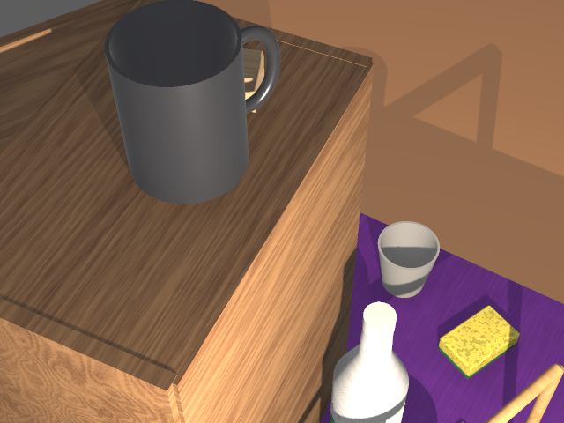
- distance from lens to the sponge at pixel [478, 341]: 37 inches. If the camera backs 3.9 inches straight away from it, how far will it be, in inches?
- That would be 40.9 inches.
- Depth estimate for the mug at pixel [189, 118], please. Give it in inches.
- The camera is 18.7 inches from the mug at pixel [189, 118].
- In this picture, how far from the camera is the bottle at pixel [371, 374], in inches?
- Depth: 28.2 inches.
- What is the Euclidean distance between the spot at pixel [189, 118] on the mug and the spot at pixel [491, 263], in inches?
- It comes to 51.4 inches.
